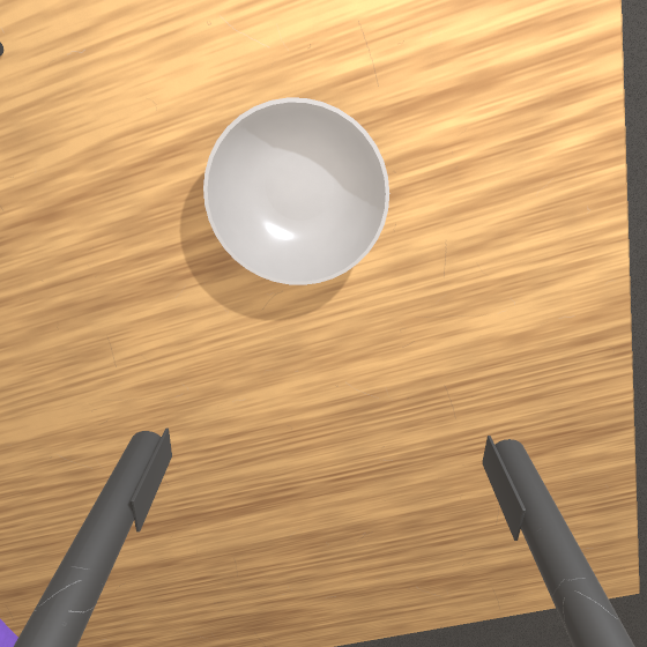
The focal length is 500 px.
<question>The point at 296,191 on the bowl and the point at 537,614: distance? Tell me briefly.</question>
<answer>Around 229.1 cm.</answer>
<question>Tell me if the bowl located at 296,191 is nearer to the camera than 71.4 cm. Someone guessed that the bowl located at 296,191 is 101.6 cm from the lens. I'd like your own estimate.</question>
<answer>Yes.</answer>
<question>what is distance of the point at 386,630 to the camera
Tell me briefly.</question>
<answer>Somewhere near 69.8 cm.</answer>
